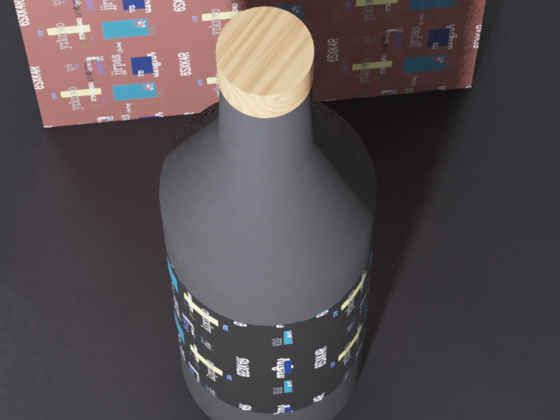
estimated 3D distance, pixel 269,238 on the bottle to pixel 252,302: 1.5 inches
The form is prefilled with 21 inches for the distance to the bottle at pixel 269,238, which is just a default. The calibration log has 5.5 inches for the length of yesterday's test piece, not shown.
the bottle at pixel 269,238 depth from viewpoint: 32.5 inches
